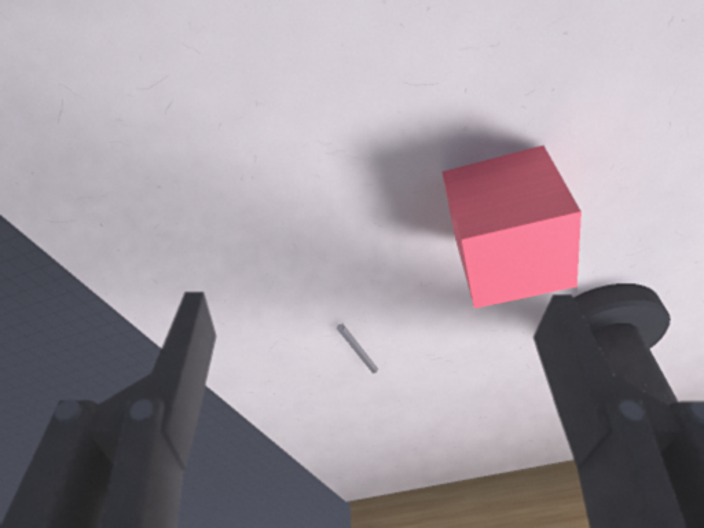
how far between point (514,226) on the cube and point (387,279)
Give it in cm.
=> approx 13 centimetres
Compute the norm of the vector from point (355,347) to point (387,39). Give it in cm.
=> About 25 centimetres, straight-line.
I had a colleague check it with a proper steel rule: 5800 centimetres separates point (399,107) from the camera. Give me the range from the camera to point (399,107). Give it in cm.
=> I think there's been a mix-up: it looks like 27 centimetres, not 5800 centimetres.
